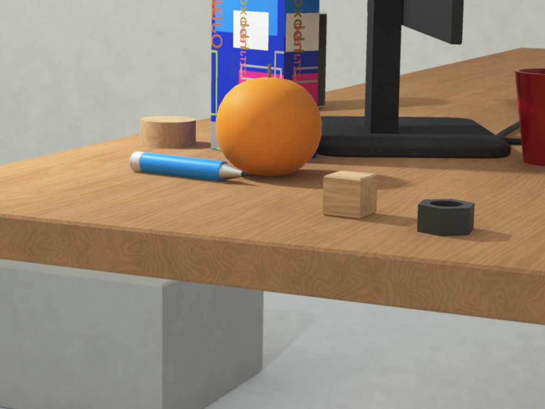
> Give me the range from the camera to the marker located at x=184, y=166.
101.4 centimeters.
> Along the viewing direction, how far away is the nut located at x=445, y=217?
81.7 centimeters.
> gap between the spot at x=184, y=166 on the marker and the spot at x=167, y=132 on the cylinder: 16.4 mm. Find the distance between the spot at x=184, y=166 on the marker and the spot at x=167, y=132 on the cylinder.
That 16.4 mm doesn't fit this picture. I'd estimate 16.4 centimeters.
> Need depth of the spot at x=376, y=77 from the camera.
121 centimeters.
